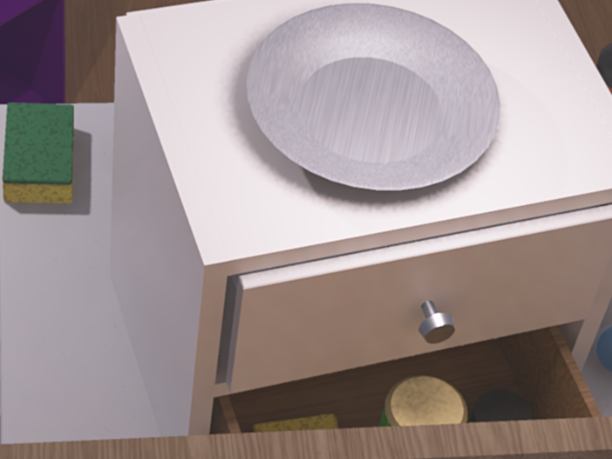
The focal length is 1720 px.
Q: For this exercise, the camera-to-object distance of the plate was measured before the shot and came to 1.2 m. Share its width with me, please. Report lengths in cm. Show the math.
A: Depth = 120.0 cm, as given
Endpoints: (247, 78), (499, 114)
Span in pixels = sqrt((499 - 247)**2 + (114 - 78)**2) = 255 px
Actual span = depth * span in pixels / focal length = 120.0 * 255 / 1720 = 17.8 cm
